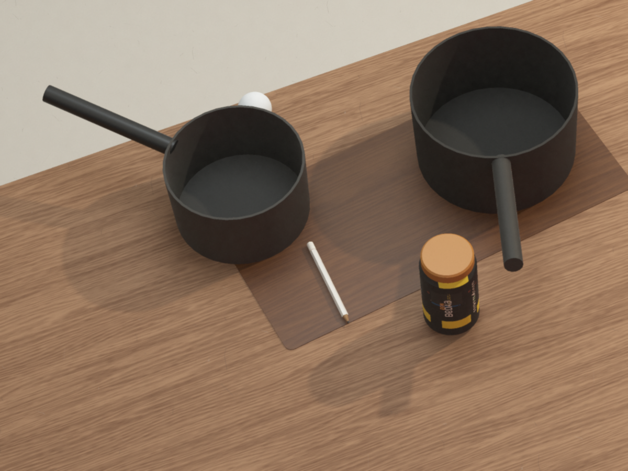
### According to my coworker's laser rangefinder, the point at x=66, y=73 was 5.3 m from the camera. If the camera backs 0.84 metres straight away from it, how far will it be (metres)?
6.14

